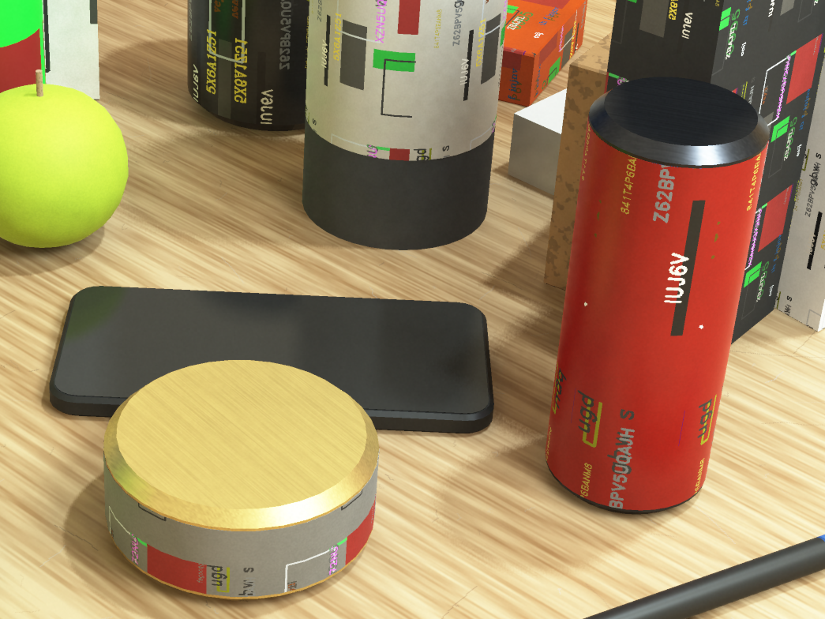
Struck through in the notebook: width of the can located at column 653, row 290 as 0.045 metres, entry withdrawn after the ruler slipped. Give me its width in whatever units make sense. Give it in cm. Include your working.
Depth ≈ 57.8 cm
Endpoints: (567, 279), (737, 311)
Size in pixels = sqrt((737 - 567)^2 + (311 - 279)^2) = 173 px
Focal length ≈ 1890 px
Actual size = depth * size in pixels / focal length = 57.8 * 173 / 1890 = 5.3 cm
